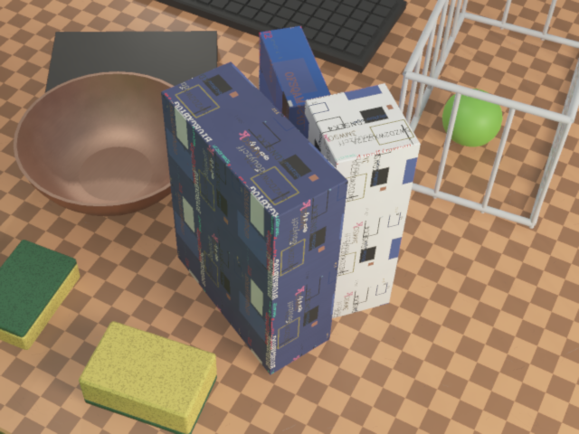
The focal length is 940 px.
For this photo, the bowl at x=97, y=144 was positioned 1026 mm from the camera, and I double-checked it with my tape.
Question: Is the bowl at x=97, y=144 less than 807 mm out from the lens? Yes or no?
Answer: no

